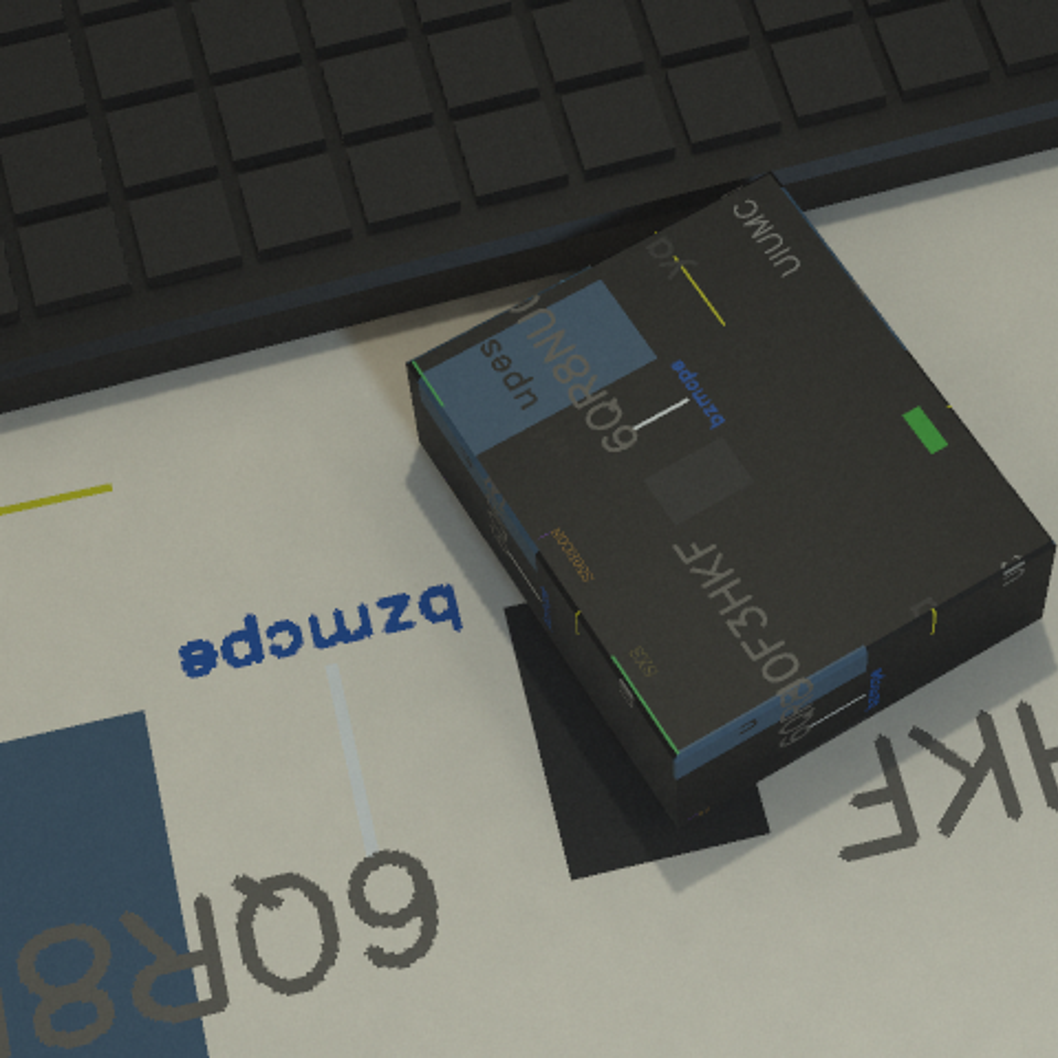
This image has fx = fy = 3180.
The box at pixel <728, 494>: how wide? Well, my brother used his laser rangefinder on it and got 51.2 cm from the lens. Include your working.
Distance = 51.2 cm (given)
Endpoints: (535, 615), (915, 362)
Size in pixels = sqrt((915 - 535)**2 + (615 - 362)**2) = 457 px
Physical size = distance * size in pixels / focal length = 51.2 * 457 / 3180 = 7.4 cm
